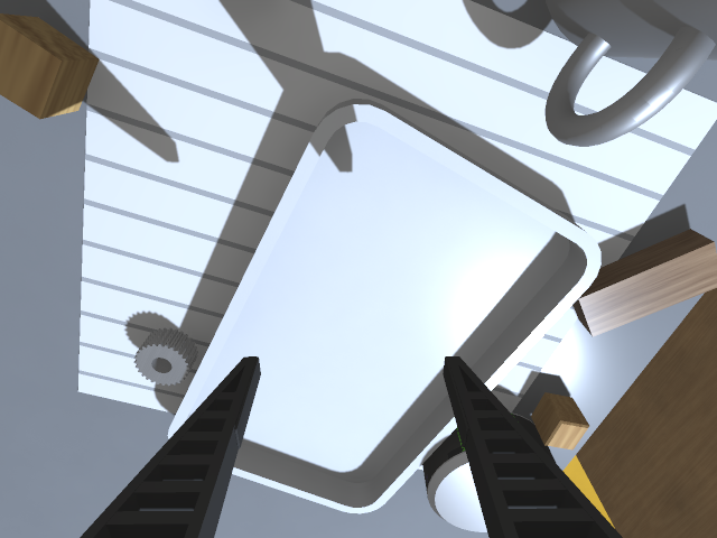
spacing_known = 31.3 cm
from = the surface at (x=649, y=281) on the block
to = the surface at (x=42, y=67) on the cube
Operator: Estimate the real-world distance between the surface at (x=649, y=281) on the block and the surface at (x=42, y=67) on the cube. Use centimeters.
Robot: 31.3 cm
